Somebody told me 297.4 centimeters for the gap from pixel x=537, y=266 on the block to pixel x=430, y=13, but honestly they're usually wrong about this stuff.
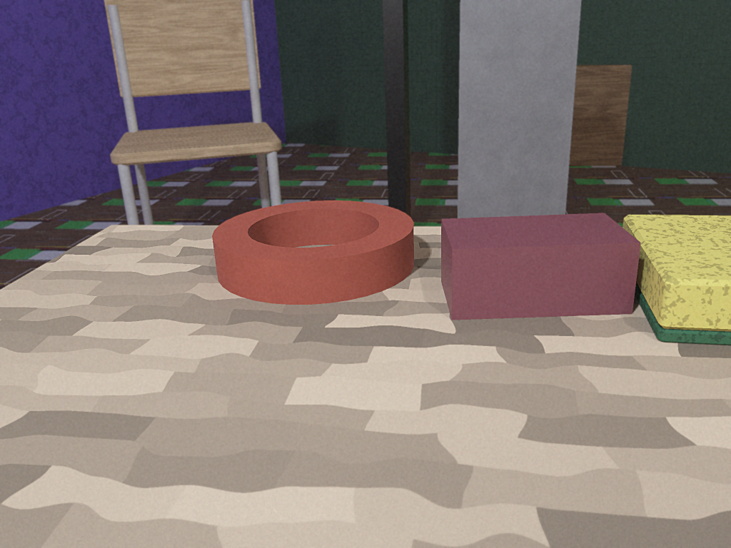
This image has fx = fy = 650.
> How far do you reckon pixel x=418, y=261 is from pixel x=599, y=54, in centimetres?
~325.9 centimeters
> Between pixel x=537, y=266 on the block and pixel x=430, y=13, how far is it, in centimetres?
Somewhere around 362.9 centimeters.
